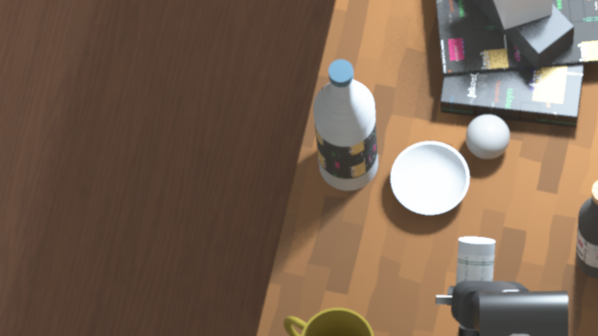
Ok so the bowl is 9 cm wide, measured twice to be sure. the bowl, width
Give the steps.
True size: about 9.0 cm (your figure)
So the width is 9.0 cm.
